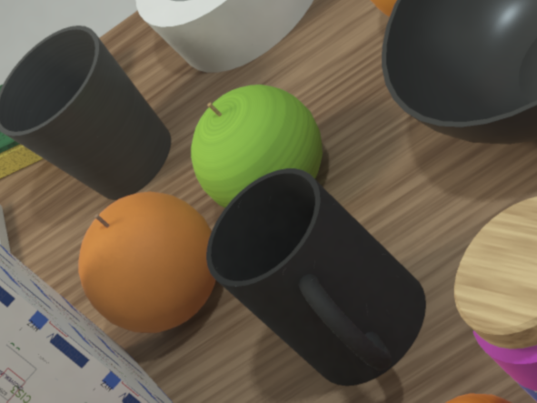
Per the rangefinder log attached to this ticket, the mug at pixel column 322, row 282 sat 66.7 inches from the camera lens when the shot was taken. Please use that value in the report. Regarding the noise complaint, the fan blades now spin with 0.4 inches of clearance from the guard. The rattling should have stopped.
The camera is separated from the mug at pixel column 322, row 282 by 66.7 inches.
